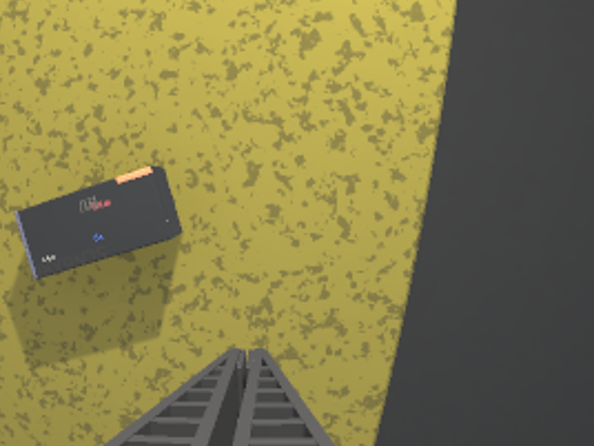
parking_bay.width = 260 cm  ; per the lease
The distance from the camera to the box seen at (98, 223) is 24.8 cm.
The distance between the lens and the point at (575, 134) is 122.6 cm.
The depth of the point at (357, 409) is 29.1 cm.
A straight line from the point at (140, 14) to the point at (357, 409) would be 24 cm long.
